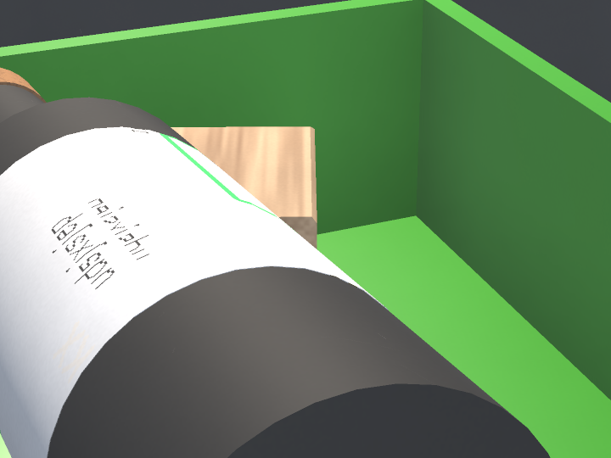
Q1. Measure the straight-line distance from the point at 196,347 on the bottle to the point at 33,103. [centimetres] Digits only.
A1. 16.9

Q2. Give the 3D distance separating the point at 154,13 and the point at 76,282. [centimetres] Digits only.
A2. 51.7

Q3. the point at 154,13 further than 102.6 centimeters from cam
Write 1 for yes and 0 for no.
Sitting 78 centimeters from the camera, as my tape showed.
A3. 0

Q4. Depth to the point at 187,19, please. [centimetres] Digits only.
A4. 77.9

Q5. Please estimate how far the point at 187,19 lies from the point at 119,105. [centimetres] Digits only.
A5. 47.3

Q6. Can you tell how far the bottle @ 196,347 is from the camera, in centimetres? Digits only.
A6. 20.3

